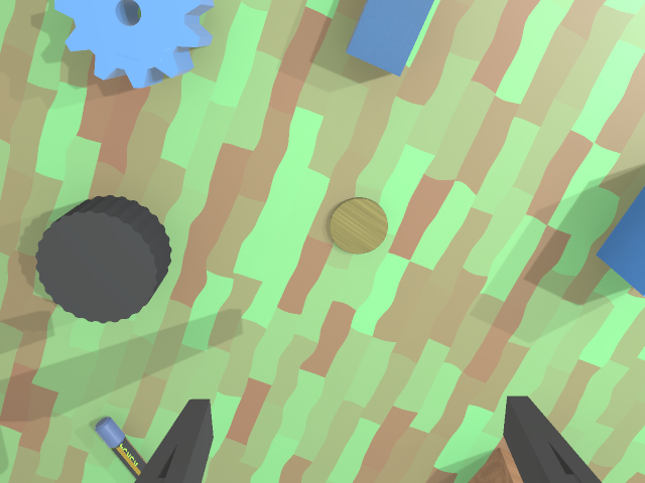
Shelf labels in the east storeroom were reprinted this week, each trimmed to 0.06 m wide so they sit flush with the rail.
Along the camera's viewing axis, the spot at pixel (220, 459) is 0.26 m out.
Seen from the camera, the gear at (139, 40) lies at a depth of 0.18 m.
